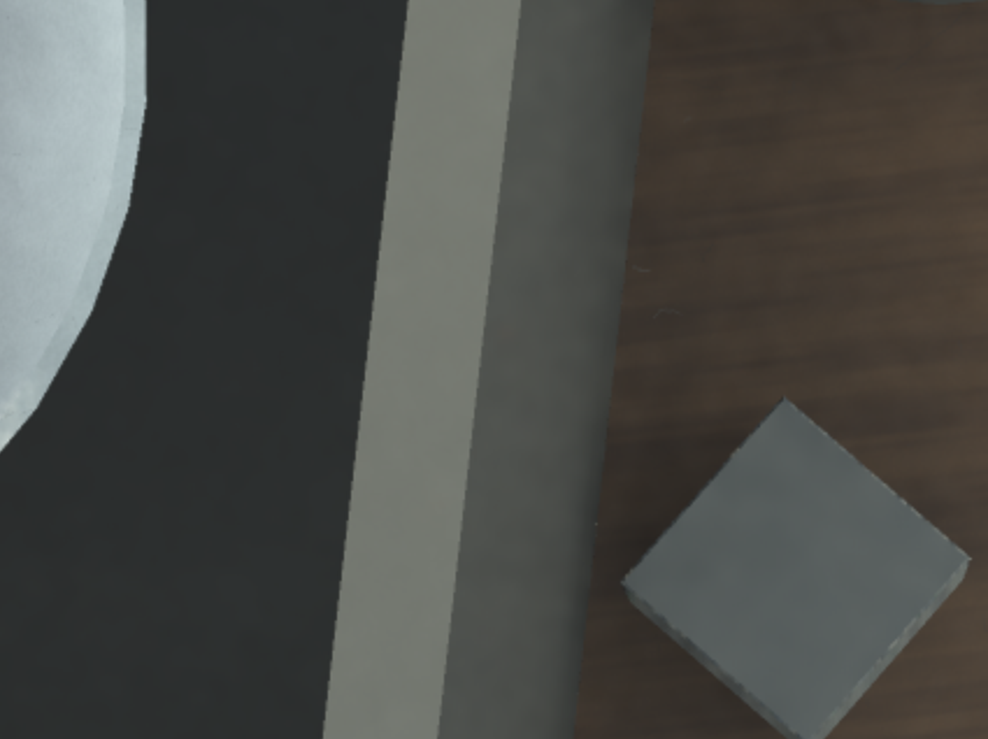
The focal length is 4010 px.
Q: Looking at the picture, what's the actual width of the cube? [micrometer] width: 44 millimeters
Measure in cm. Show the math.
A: Real size = 4.4 cm (as stated)
There's nothing to calculate: the width is 4.4 cm.
